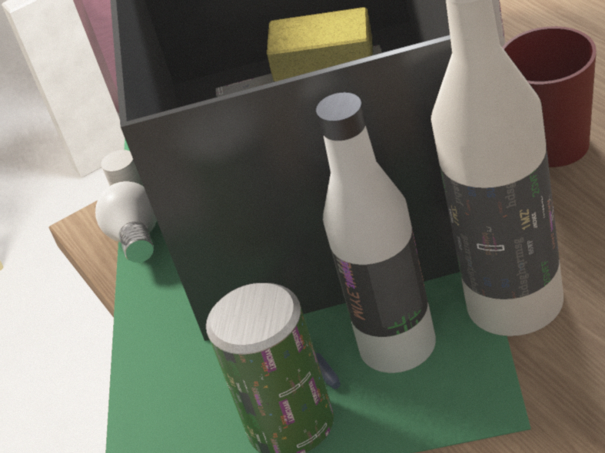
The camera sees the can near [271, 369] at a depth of 87 cm.
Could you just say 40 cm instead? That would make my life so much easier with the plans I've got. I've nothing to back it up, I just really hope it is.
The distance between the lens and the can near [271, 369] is 87 cm.
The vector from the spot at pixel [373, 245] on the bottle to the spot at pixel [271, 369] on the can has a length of 11 cm.
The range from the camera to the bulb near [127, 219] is 111 cm.
